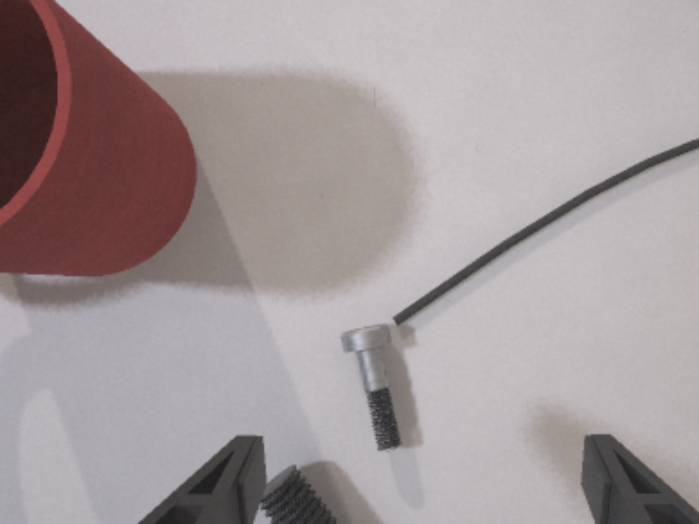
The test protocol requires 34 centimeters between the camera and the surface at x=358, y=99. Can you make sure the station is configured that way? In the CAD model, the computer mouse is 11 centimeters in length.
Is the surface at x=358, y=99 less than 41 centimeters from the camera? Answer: Yes.
